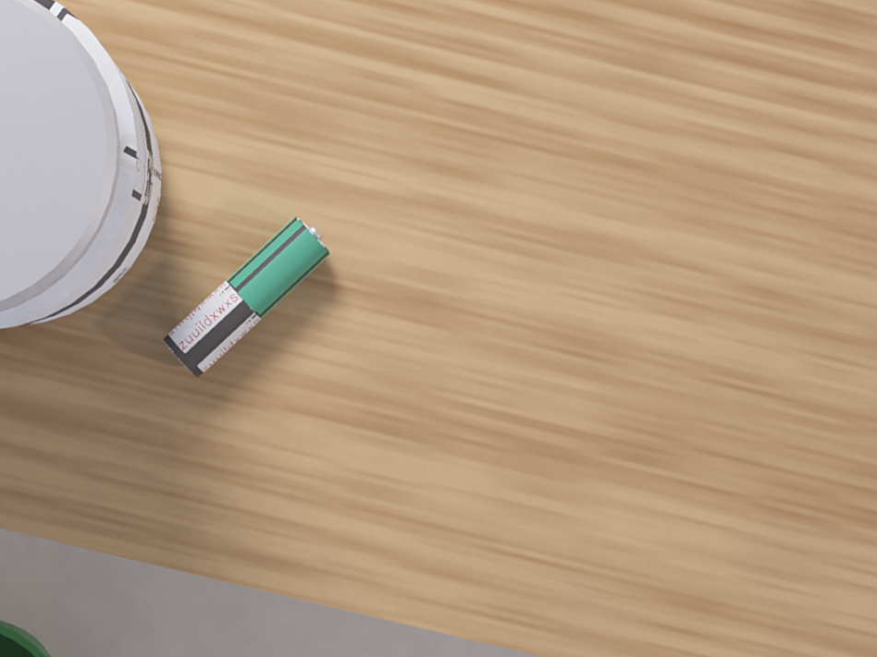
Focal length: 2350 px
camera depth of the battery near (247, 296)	63.5 cm
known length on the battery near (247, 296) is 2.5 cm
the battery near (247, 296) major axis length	2.5 cm
